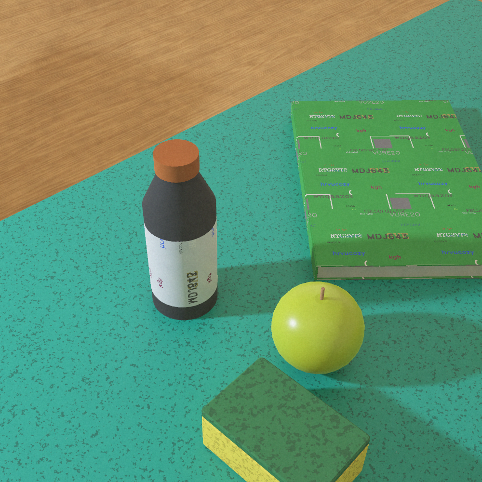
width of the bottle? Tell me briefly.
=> 0.05 metres, roughly.
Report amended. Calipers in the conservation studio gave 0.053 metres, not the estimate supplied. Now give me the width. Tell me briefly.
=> 0.053 metres
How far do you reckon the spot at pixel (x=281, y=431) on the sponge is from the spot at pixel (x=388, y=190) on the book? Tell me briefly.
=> It comes to 0.298 metres.
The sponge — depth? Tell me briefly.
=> The depth is 0.442 metres.
